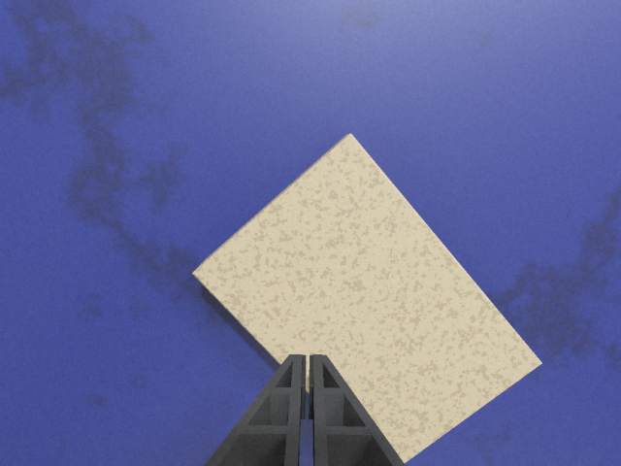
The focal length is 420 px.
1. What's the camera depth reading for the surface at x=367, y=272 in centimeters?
16 cm
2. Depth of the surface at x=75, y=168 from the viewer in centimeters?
17.4 cm
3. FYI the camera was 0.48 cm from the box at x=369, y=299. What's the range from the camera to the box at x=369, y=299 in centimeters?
About 16.2 cm, going by the photo. Is 0.48 cm a typo?
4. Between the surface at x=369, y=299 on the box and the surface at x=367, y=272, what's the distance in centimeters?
1.1 cm
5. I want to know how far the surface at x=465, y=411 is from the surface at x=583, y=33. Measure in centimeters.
15.5 cm
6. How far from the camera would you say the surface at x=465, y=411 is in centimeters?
17.2 cm
